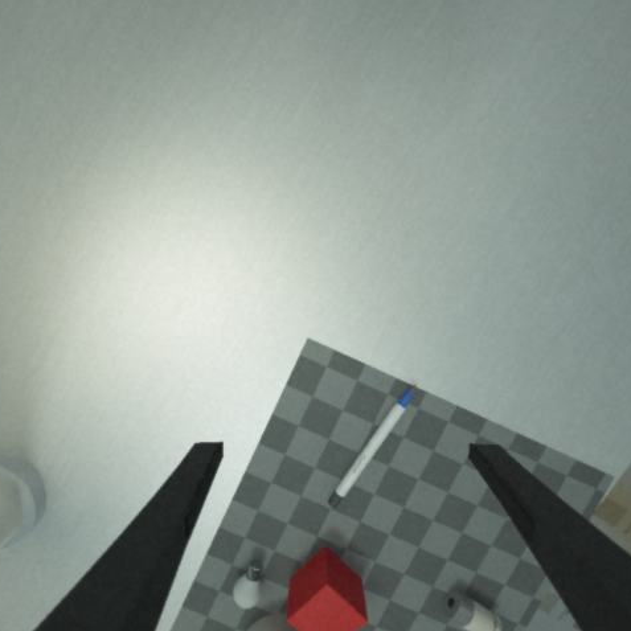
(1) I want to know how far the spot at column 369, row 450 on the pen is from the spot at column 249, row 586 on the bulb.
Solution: approximately 17.5 centimeters
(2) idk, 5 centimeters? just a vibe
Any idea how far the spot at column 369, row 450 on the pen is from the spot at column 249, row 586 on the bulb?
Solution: approximately 17.5 centimeters
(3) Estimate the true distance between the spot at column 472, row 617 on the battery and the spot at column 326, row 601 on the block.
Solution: approximately 14.9 centimeters
